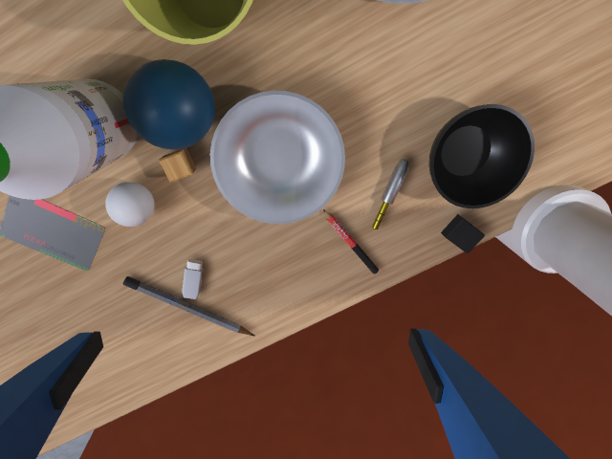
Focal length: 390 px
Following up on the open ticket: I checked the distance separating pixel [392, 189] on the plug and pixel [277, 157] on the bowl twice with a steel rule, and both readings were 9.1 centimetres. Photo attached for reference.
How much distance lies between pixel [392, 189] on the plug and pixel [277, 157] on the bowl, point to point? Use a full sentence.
The distance from pixel [392, 189] on the plug to pixel [277, 157] on the bowl is 9.1 centimetres.
